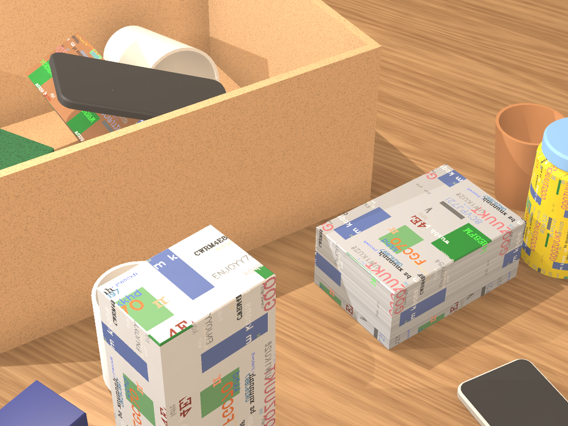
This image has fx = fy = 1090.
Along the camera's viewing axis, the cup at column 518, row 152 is 39 inches out.
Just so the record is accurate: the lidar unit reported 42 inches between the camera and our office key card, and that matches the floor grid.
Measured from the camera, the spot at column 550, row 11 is 52 inches away.
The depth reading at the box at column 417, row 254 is 35 inches.
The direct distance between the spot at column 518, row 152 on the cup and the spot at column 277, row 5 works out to 11 inches.
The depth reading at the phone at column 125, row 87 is 36 inches.
